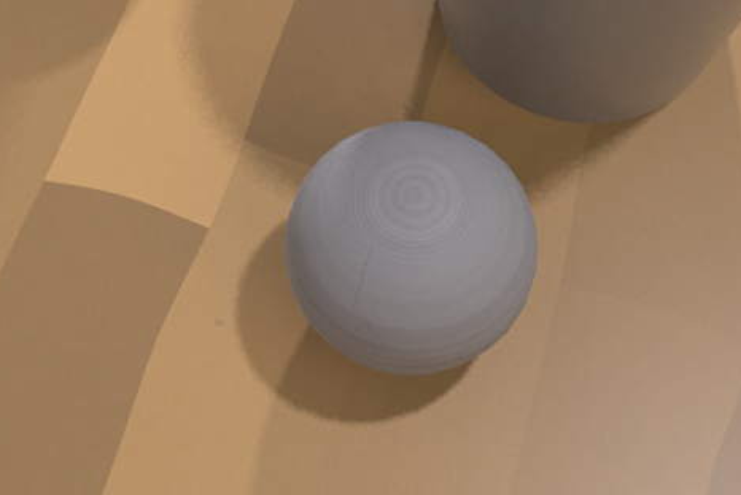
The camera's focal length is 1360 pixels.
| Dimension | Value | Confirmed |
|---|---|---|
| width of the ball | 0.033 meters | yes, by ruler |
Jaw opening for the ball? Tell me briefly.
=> 0.033 meters, as you mentioned.
